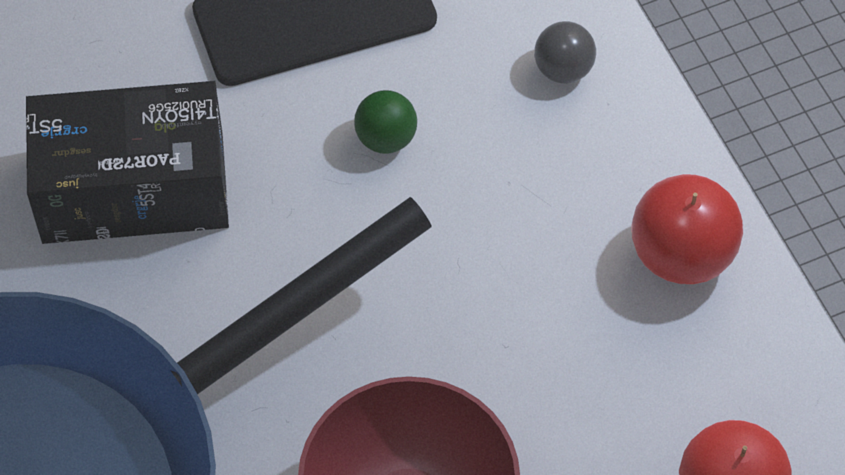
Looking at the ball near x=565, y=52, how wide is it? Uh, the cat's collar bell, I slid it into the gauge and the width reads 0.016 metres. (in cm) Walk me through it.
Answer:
Depth: about 132.8 cm
Opposite edges: (543, 30), (587, 74)
Size in the image = sqrt((587 - 543)^2 + (74 - 30)^2) = 62 px
Focal length: about 2090 px
Physical size = depth * size in the image / focal length = 132.8 * 62 / 2090 = 3.9 cm
